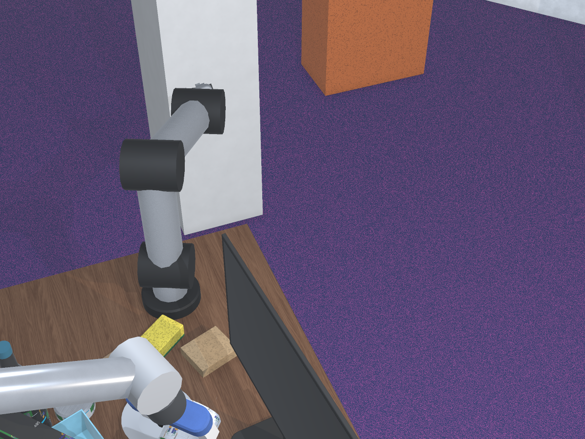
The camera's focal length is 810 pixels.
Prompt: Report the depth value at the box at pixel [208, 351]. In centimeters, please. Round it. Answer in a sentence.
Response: The box at pixel [208, 351] has a depth from the camera of 184 cm.

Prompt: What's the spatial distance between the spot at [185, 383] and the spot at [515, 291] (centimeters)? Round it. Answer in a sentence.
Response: The Euclidean distance from the spot at [185, 383] to the spot at [515, 291] measures 152 cm.

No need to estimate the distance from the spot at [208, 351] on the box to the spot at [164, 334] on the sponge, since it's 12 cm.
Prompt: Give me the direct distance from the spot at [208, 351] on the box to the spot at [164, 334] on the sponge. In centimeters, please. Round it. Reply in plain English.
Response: Straight-line distance, the spot at [208, 351] on the box to the spot at [164, 334] on the sponge: 12 cm.

